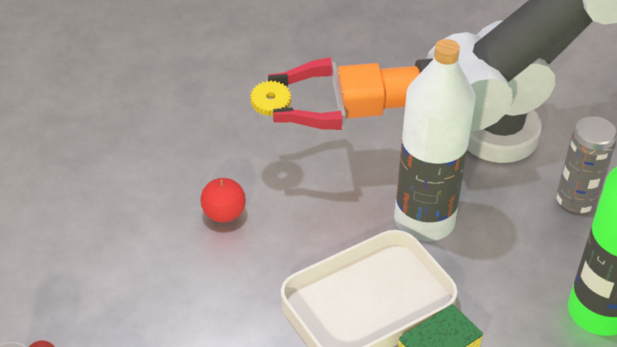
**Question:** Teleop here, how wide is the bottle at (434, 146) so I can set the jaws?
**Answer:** 0.09 m

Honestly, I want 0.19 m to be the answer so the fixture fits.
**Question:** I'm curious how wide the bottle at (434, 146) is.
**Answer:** 0.09 m

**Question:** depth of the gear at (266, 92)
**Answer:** 1.44 m

